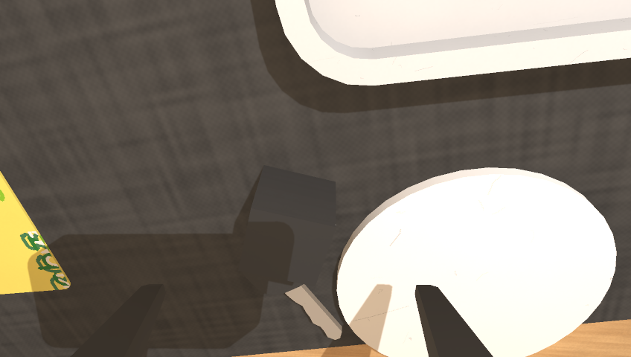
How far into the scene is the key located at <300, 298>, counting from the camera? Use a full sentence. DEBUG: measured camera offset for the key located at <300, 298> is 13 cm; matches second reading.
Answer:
Seen from the camera, the key located at <300, 298> lies at a depth of 13 cm.
